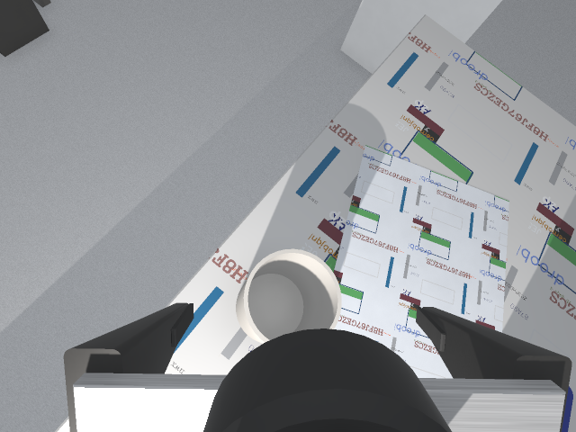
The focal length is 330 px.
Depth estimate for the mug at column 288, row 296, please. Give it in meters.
0.34

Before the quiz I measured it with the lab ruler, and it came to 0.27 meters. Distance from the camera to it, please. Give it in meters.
0.27

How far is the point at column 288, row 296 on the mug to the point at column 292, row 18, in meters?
1.2

